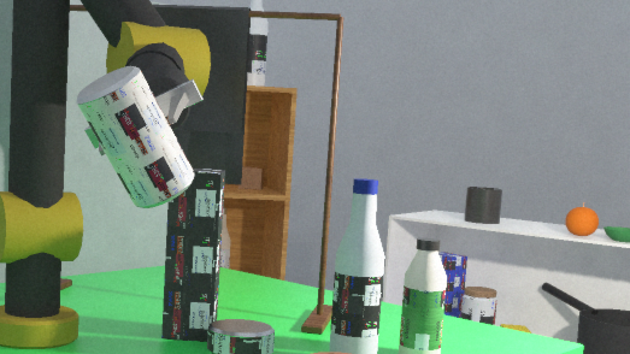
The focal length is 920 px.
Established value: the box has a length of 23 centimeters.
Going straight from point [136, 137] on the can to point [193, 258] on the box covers 39.4 centimeters.
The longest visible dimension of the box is 23 centimeters.
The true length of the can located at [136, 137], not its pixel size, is 13.3 centimeters.
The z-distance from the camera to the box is 122.8 centimeters.
